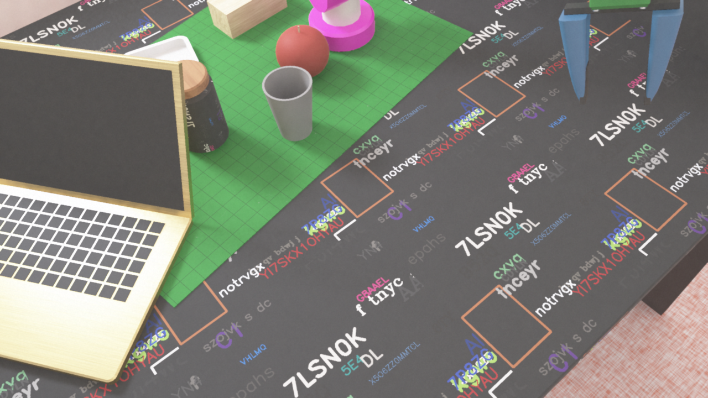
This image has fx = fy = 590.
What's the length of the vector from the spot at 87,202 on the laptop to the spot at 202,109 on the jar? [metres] 0.194 m
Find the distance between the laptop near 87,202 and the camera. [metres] 0.763 m
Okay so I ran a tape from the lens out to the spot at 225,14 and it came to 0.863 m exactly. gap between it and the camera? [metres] 0.863 m
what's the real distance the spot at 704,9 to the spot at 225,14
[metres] 0.66 m
